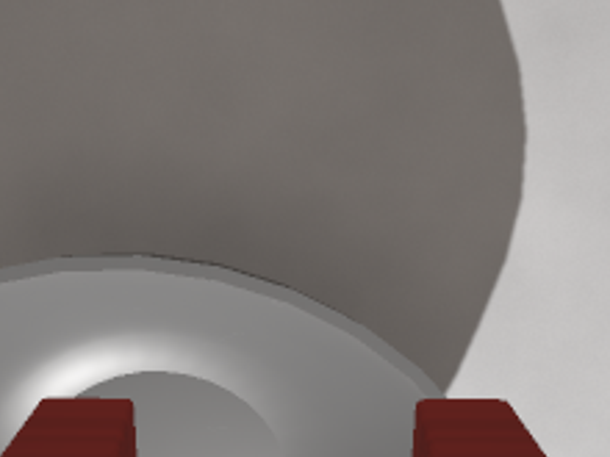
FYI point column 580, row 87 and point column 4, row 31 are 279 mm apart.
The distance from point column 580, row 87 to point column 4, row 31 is 279 mm.
